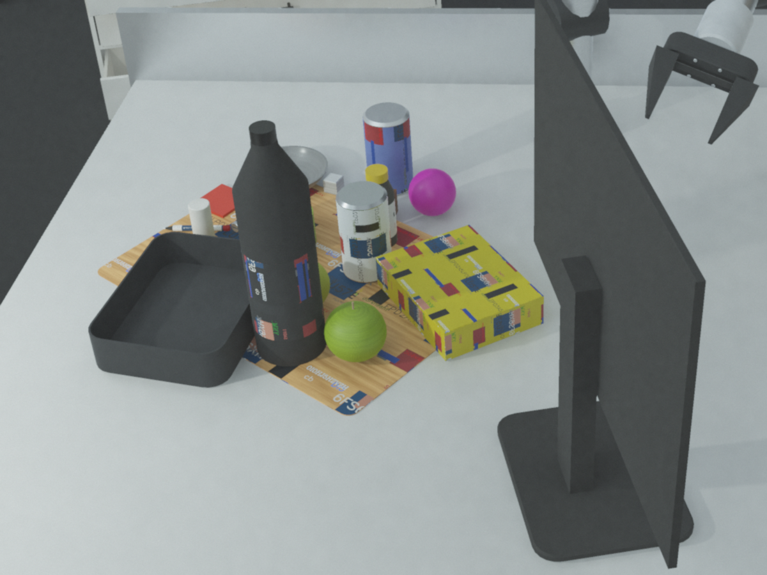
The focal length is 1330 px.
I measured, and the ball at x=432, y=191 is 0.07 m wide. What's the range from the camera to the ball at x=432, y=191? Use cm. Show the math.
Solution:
True span ≈ 7.0 cm (from the question)
Opposite edges: (408, 191), (456, 191)
Span in pixels = 456 - 408 = 48 px
Distance = focal length * true span / span in pixels = 1330 * 7.0 / 48 = 194.0 cm
